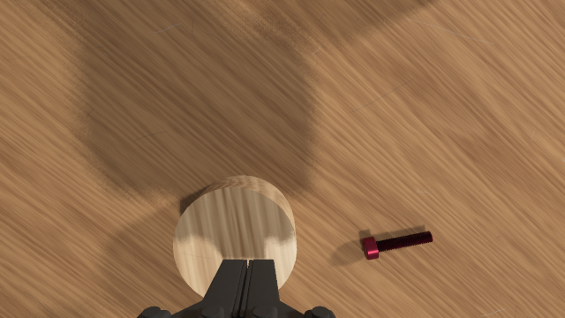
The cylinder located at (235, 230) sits 15.2 centimeters from the camera.
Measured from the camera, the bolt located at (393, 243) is 17.6 centimeters away.
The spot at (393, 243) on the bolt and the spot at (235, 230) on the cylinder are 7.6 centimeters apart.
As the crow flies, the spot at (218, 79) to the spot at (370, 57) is 7.1 centimeters.
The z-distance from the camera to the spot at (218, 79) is 16 centimeters.
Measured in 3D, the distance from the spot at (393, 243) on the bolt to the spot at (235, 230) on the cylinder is 7.6 centimeters.
